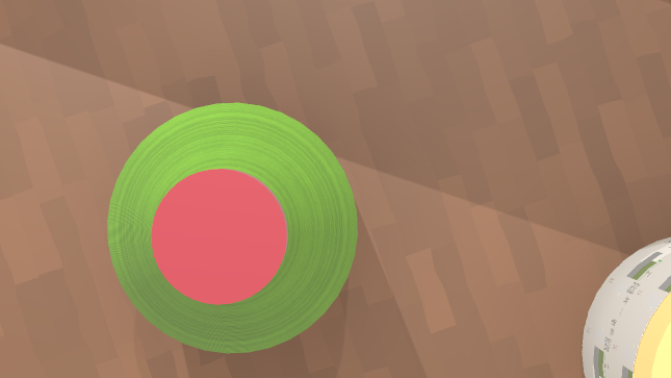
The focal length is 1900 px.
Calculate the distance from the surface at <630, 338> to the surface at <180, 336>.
13 cm

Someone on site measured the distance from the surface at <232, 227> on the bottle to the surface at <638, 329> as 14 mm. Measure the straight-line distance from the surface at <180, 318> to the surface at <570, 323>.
18 cm

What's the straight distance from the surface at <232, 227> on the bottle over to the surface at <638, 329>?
About 14 cm, going by the photo. Is 14 mm a typo?

